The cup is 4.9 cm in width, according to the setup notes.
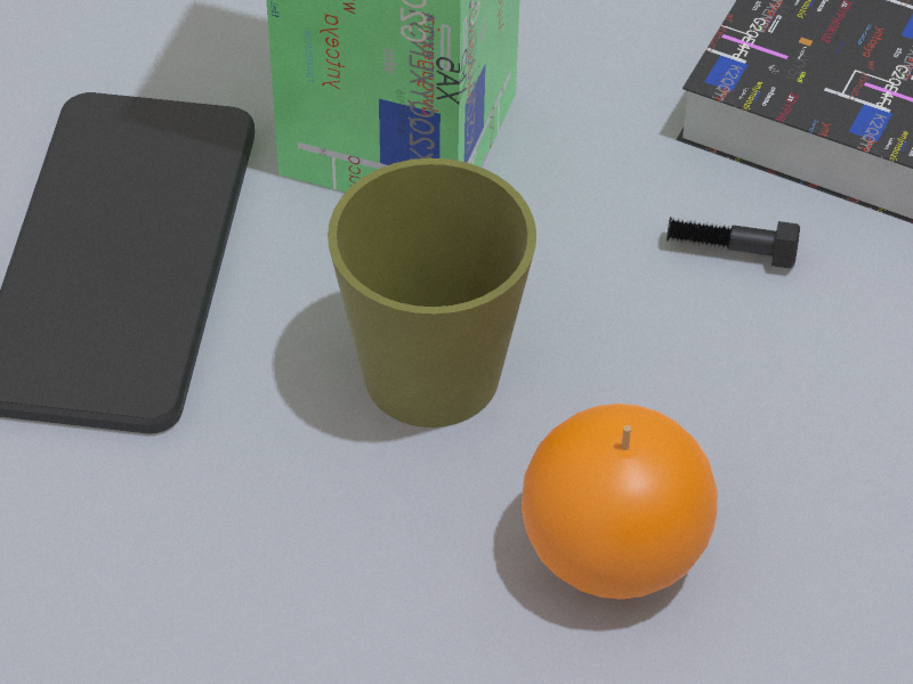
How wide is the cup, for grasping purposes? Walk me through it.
Physical size = 4.9 cm (from the question)
There's nothing to calculate: the width is 4.9 cm.
